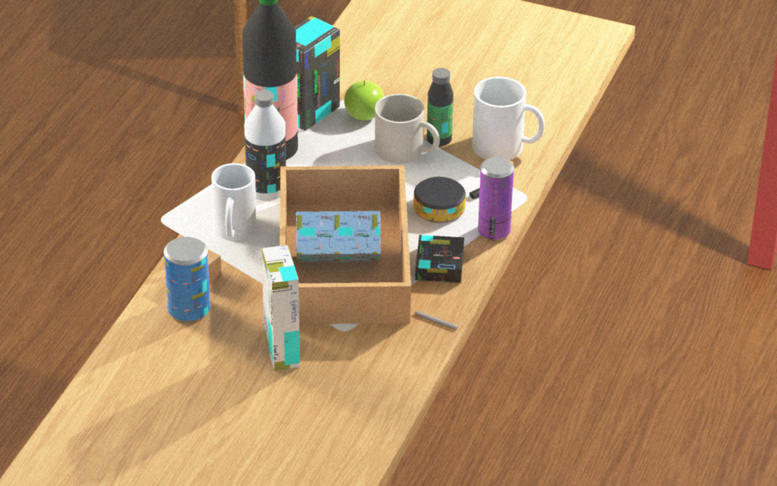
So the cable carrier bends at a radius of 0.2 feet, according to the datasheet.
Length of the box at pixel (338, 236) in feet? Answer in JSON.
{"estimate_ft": 0.4}

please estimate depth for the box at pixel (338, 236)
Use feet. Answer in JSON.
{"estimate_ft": 12.1}

